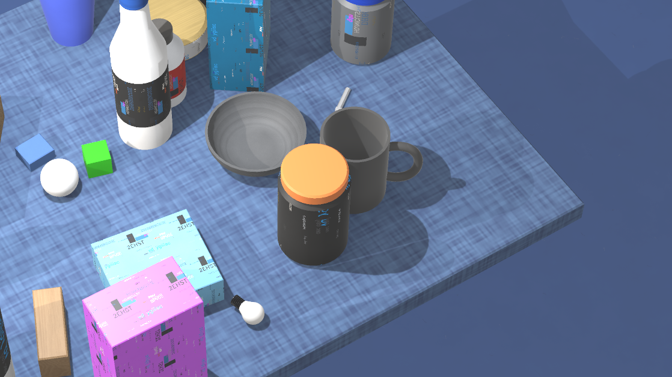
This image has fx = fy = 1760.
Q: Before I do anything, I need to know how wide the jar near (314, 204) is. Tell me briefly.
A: In reality, the jar near (314, 204) is 0.07 m wide.
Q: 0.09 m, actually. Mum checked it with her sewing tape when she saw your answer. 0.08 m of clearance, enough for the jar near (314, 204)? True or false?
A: False
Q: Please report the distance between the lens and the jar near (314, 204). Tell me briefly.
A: The z-distance from the camera to the jar near (314, 204) is 2.18 m.
